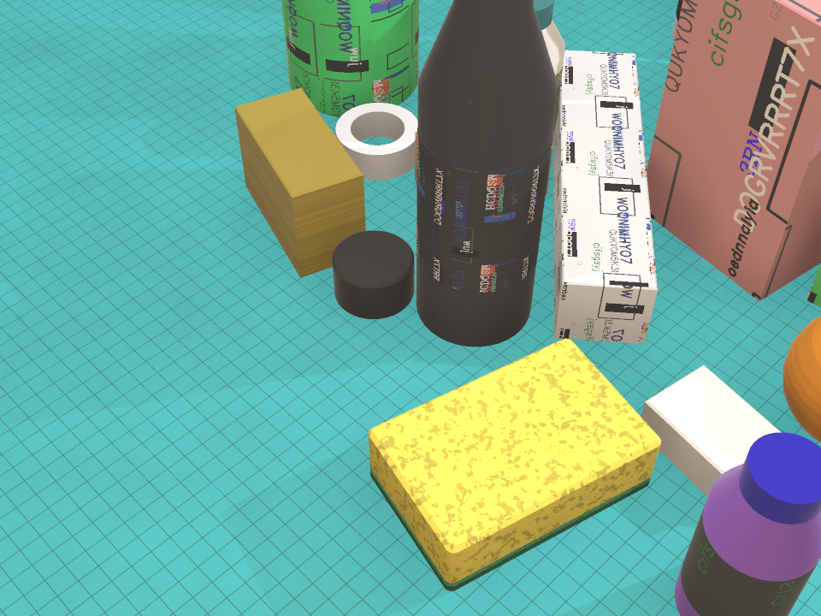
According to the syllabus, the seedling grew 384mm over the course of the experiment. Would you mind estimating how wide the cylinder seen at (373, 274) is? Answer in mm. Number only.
41
